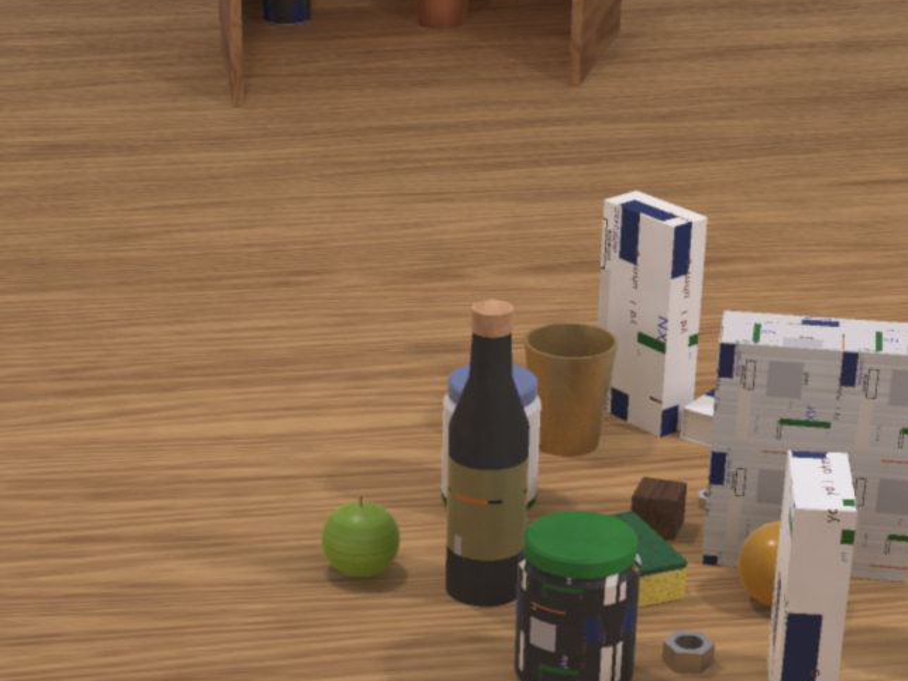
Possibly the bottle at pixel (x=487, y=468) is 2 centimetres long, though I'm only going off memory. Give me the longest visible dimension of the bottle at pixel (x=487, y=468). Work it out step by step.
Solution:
Depth ≈ 171.8 cm
Endpoints: (483, 605), (493, 301)
Apparent size = √((493 - 483)² + (605 - 301)²) = 304 px
Focal length ≈ 2330 px
Real size = depth × apparent size / focal length = 171.8 × 304 / 2330 = 22.4 cm
